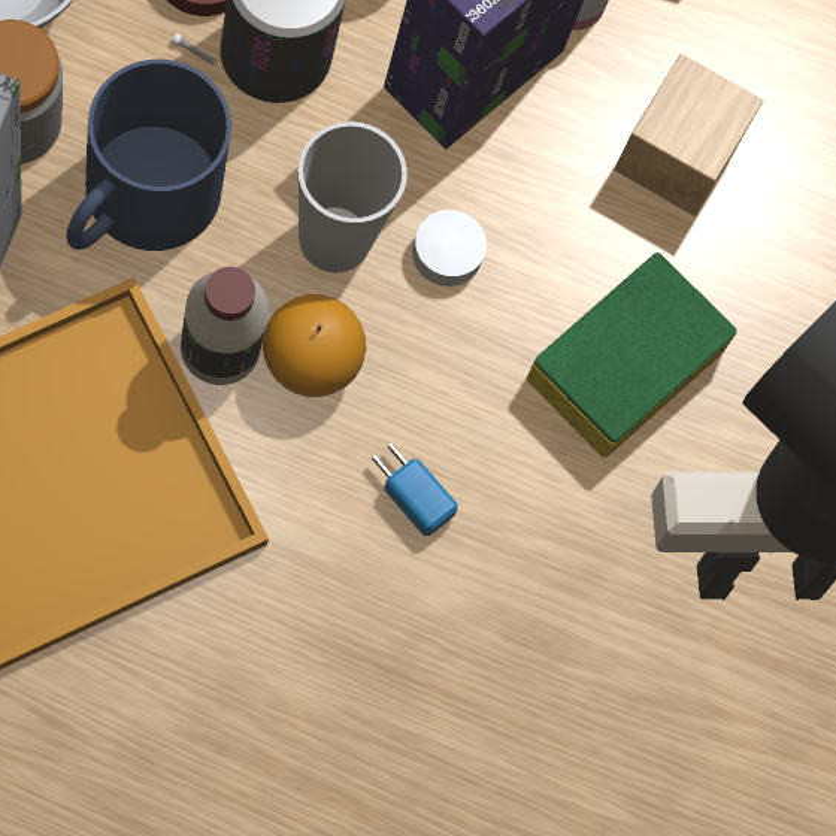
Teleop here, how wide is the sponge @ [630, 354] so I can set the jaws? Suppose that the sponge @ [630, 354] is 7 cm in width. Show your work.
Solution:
Real size ≈ 7.0 cm (given)
No estimate is needed, so the answer is 7.0 cm.
